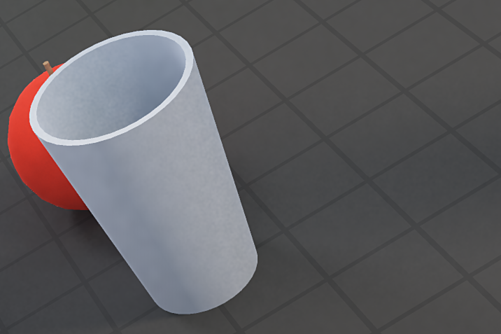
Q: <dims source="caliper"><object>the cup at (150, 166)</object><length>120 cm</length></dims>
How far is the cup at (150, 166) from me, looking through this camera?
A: About 625 millimetres.
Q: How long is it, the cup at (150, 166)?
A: It looks closer to 115 millimetres, so I'd double-check that 120 cm.
